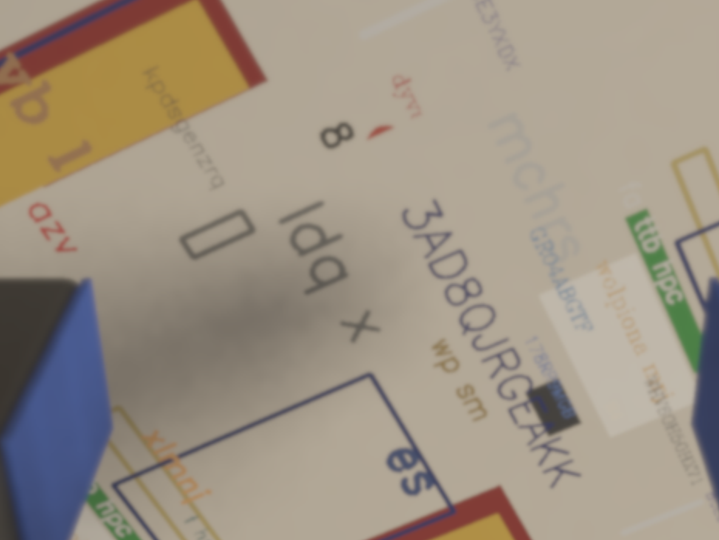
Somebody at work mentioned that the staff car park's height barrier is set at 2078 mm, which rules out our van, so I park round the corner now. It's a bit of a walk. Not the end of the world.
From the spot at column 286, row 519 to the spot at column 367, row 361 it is 34 mm.
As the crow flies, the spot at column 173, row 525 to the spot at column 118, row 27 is 86 mm.
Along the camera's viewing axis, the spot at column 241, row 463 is 201 mm out.
